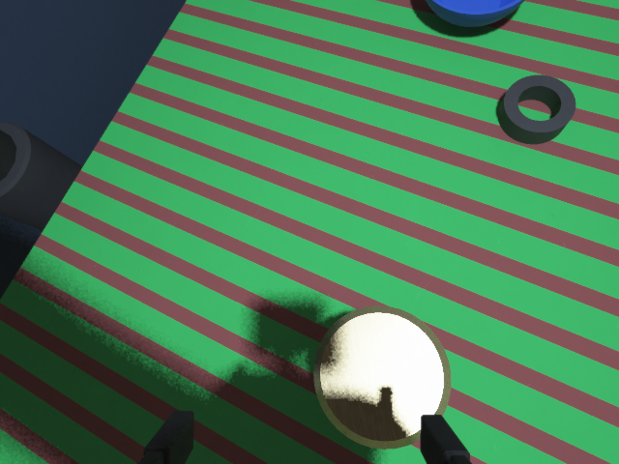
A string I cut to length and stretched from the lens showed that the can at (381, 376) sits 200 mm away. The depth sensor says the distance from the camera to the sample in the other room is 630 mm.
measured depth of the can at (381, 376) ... 200 mm
